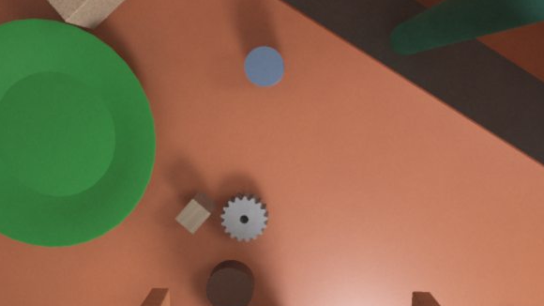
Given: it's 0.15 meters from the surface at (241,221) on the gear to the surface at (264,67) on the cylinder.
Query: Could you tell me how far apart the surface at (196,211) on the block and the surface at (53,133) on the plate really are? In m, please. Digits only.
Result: 0.167
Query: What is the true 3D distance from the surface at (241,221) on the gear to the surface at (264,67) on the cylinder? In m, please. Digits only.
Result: 0.15
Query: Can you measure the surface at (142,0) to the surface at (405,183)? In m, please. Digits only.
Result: 0.308
